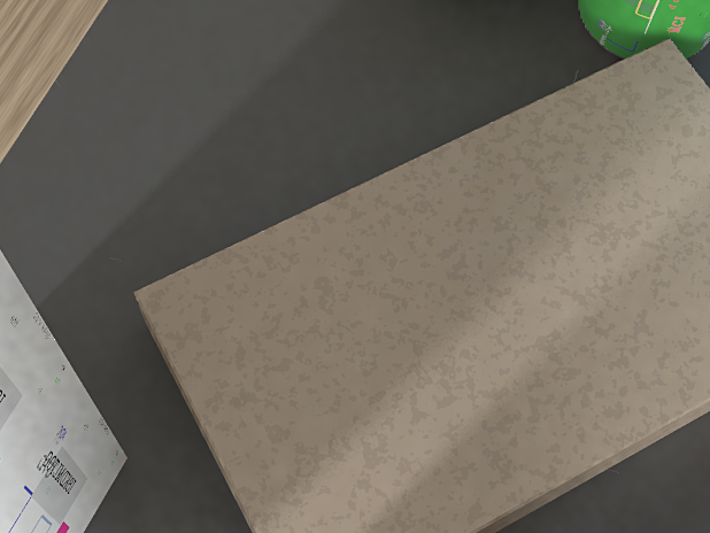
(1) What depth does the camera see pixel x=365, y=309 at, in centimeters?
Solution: The z-distance from the camera to pixel x=365, y=309 is 35.6 centimeters.
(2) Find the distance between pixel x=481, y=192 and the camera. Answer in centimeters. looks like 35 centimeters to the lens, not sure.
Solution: In camera coordinates, pixel x=481, y=192 has a depth of 37.4 centimeters.
